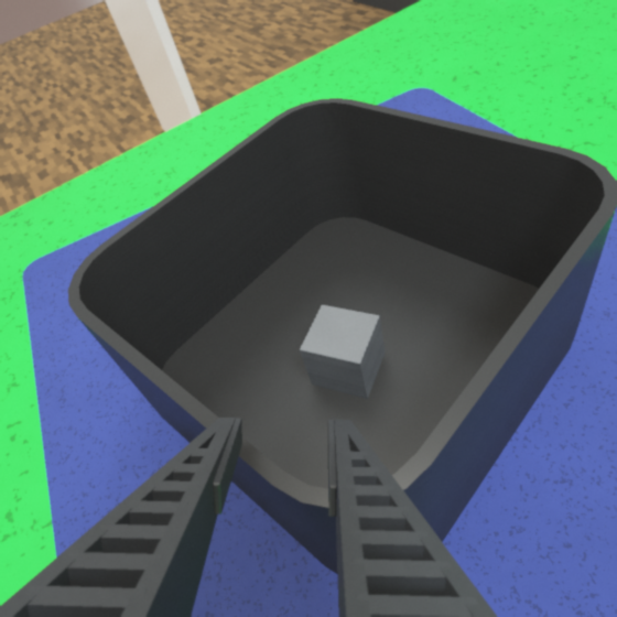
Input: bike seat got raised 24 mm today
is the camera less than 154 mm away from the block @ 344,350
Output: no
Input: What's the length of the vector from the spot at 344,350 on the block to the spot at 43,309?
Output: 222 mm or so.
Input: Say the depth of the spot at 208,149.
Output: 430 mm or so.
